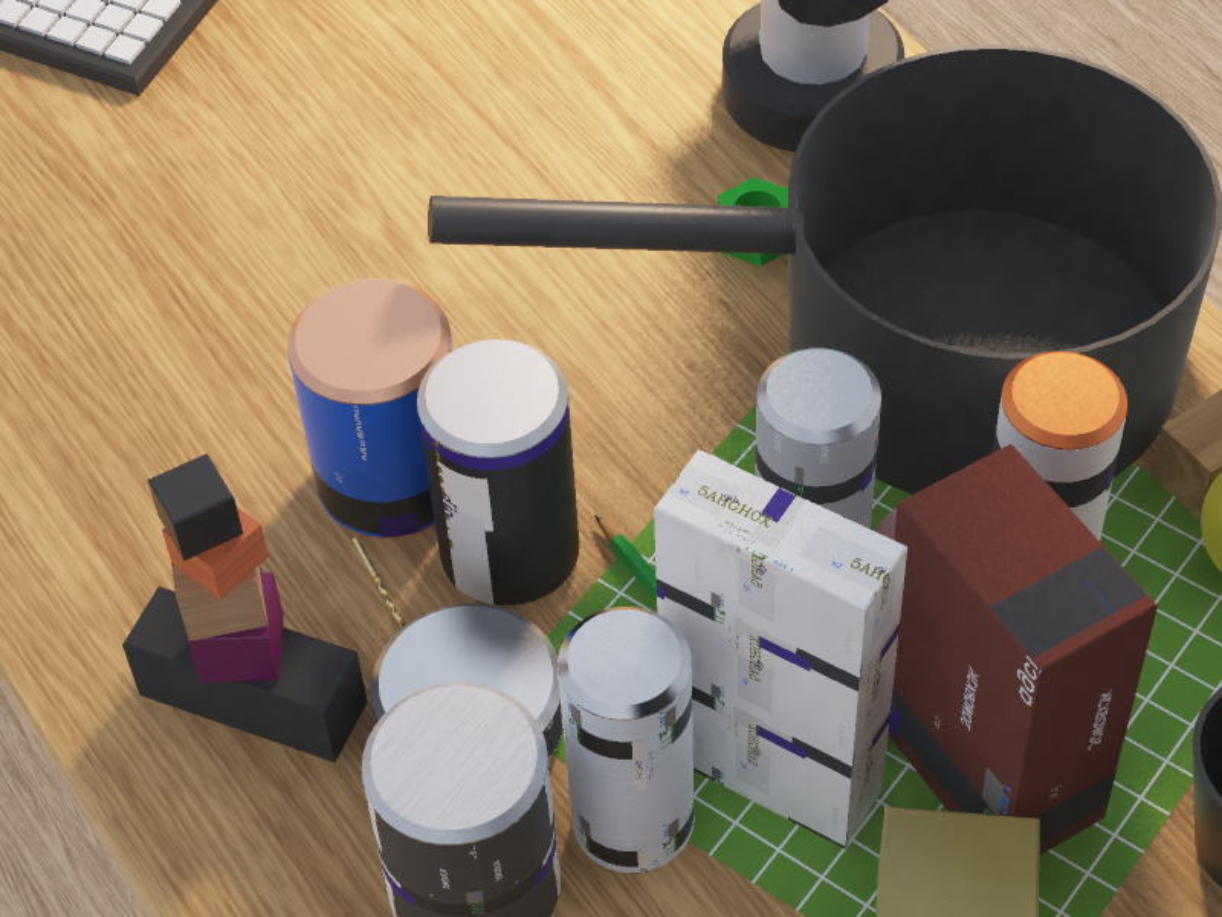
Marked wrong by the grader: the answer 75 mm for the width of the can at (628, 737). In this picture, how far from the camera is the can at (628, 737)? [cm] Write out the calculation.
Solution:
Actual size ≈ 5.1 cm
Edges: (565, 741), (692, 739)
Size in the image = √((692 - 565)² + (741 - 739)²) = 127 px
Focal length ≈ 2480 px
Depth = focal length · actual size / size in the image = 2480 · 5.1 / 127 = 99.6 cm
